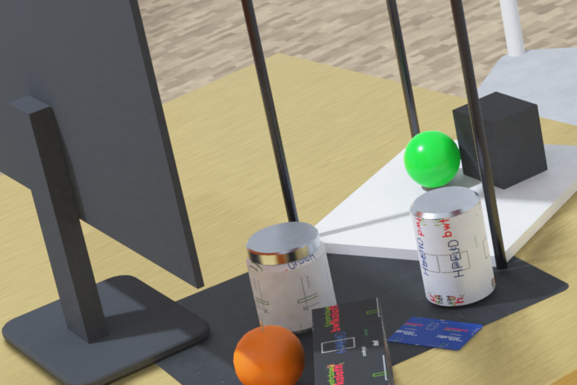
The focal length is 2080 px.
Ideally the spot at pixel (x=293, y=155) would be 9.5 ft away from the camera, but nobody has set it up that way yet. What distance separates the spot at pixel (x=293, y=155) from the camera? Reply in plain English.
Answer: 8.7 ft, roughly.
